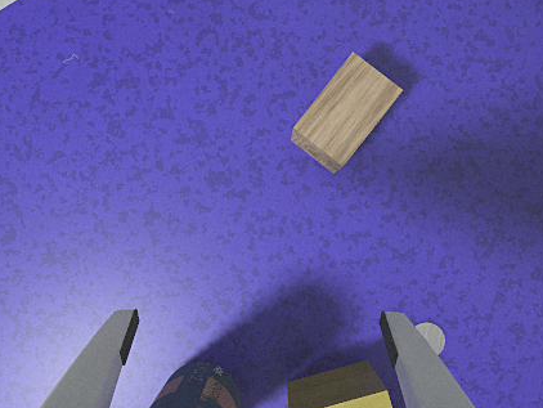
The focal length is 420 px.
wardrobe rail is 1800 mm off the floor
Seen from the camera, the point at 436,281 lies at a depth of 287 mm.
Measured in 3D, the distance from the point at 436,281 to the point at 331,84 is 148 mm.
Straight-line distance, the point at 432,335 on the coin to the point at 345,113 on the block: 158 mm.
